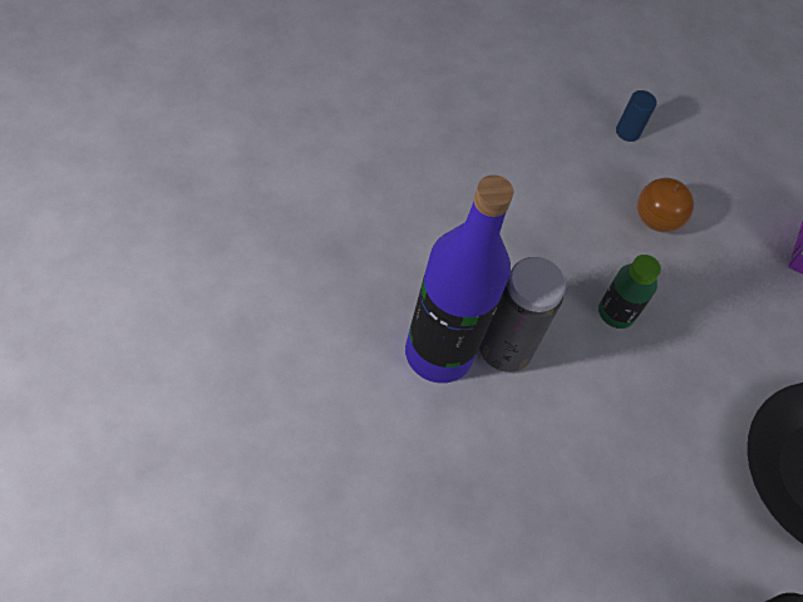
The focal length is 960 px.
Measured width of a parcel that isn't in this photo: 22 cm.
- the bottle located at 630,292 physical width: 4.4 cm
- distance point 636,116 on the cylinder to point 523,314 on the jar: 38.8 cm
